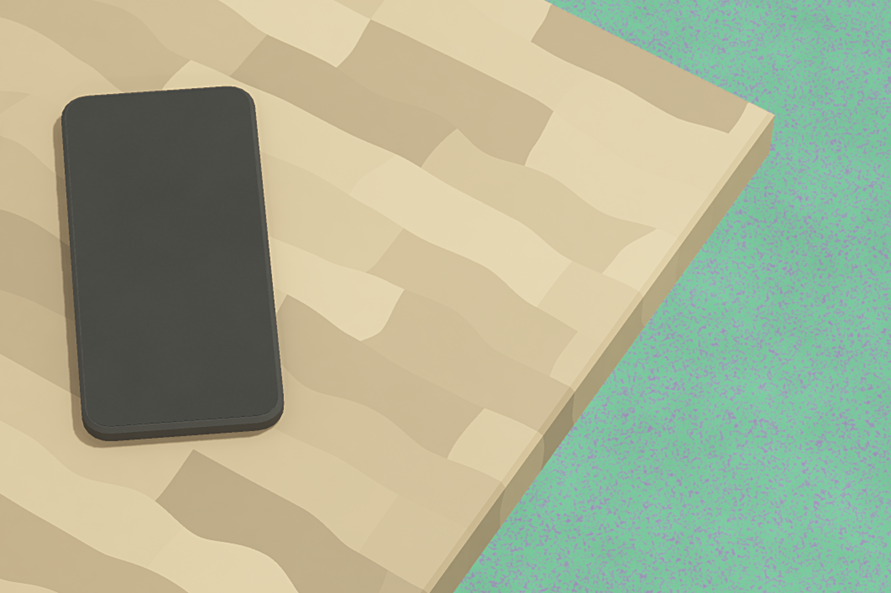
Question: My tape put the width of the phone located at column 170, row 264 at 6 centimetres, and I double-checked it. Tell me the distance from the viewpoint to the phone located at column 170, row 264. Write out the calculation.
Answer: Physical span = 6.0 cm (your figure)
Endpoints: (72, 270), (269, 256)
Span in the image = √((269 − 72)² + (270 − 256)²) = 197 px
Focal length ≈ 4640 px
Distance from the camera = focal length × physical span / span in the image = 4640 × 6.0 / 197 = 141.3 cm
